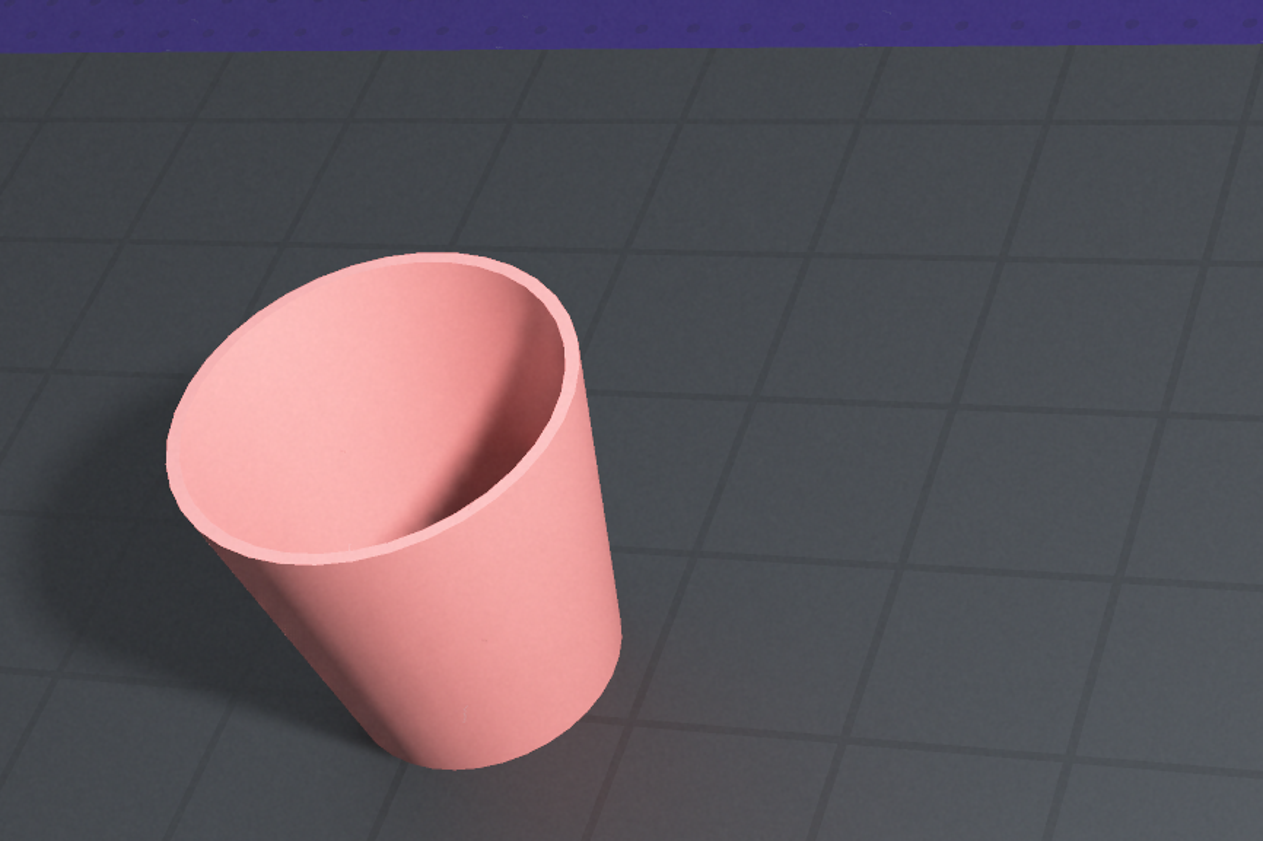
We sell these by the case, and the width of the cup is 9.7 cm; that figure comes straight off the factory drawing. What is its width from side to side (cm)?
9.7 cm
